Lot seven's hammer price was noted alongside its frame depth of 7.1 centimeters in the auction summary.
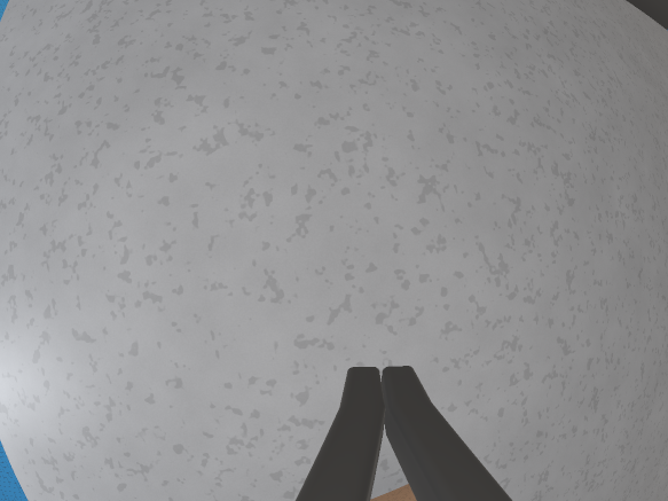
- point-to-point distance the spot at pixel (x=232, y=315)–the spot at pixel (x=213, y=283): 1.7 centimeters
